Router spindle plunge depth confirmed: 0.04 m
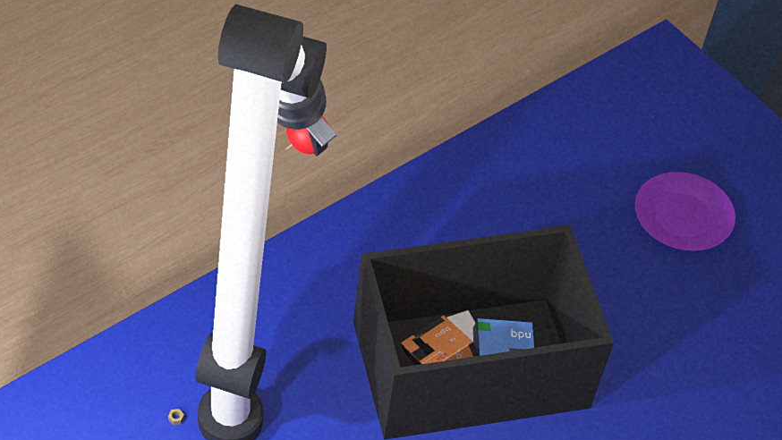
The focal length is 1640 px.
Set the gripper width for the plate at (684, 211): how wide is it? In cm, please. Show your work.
Distance ≈ 251.8 cm
Edges: (635, 211), (734, 211)
Size in the image = 734 - 635 = 99 px
True size = distance · size in the image / focal length = 251.8 · 99 / 1640 = 15.2 cm
